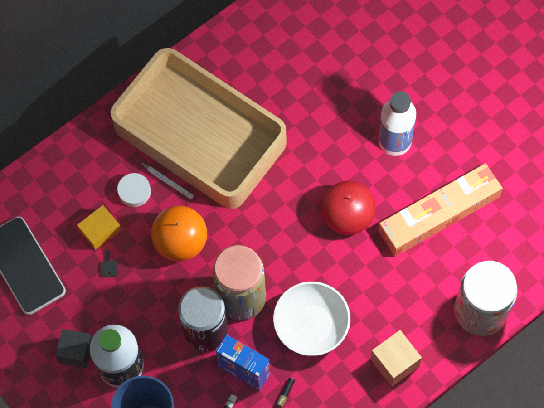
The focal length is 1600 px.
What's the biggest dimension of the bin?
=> Approx. 0.25 metres.
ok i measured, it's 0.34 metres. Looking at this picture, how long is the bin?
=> 0.34 metres.
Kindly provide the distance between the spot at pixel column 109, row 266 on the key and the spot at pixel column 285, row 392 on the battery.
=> Approx. 0.45 metres.
